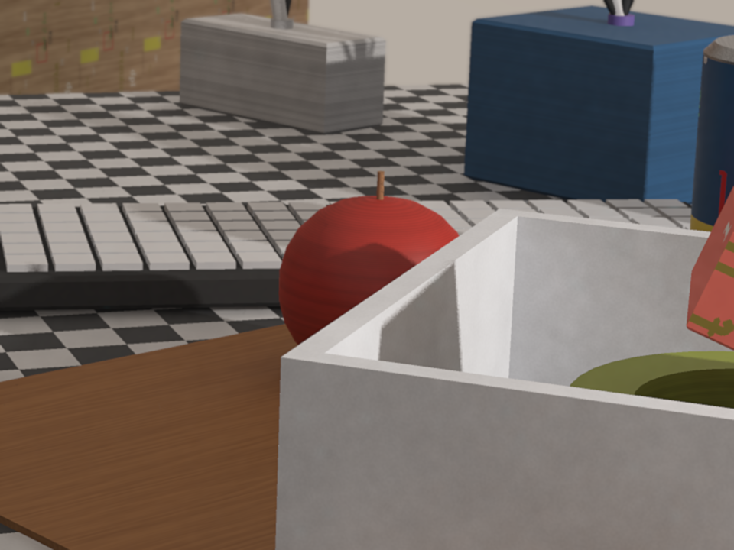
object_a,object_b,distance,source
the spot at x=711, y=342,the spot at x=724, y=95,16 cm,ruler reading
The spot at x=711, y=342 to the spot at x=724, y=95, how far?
16 cm
